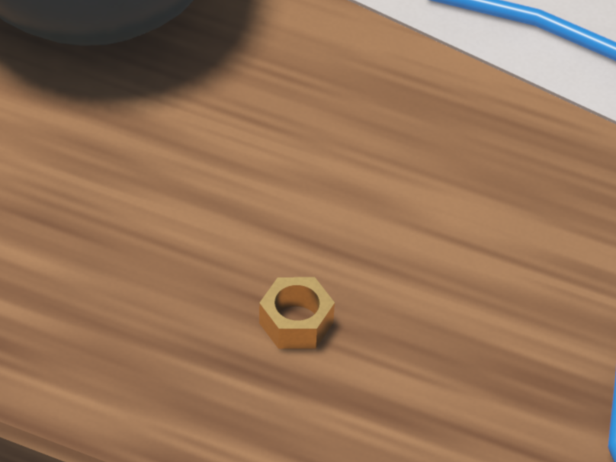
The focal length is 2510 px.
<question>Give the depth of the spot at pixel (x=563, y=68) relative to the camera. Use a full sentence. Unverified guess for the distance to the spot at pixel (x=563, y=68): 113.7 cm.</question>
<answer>Measured from the camera, the spot at pixel (x=563, y=68) is 54.4 cm away.</answer>
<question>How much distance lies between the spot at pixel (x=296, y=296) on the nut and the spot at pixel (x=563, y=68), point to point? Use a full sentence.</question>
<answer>Between the spot at pixel (x=296, y=296) on the nut and the spot at pixel (x=563, y=68), the distance is 8.8 cm.</answer>
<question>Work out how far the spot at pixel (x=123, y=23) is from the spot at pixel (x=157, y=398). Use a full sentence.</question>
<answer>Measured in 3D, the distance from the spot at pixel (x=123, y=23) to the spot at pixel (x=157, y=398) is 8.3 cm.</answer>
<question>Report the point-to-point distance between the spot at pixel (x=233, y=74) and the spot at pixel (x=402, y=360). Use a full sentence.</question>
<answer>In the real scene, the spot at pixel (x=233, y=74) and the spot at pixel (x=402, y=360) are separated by 8.4 cm, point to point.</answer>
